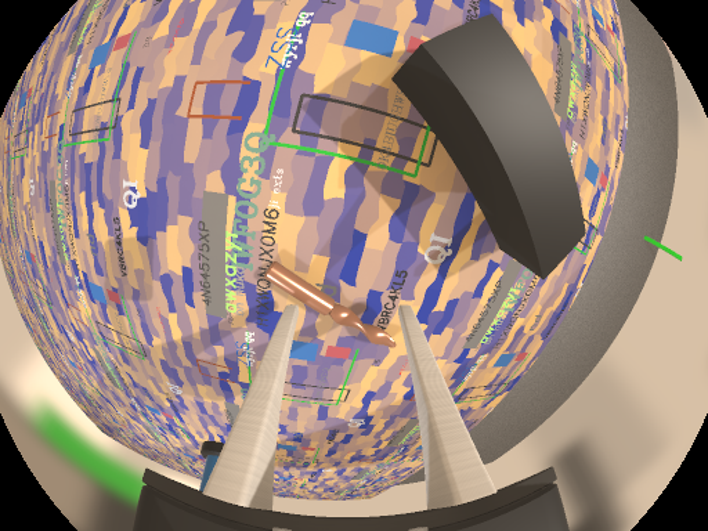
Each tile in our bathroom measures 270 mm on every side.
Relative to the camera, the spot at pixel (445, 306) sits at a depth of 155 mm.
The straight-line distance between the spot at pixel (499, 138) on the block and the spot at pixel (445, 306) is 115 mm.
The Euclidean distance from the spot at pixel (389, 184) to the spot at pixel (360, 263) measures 47 mm.
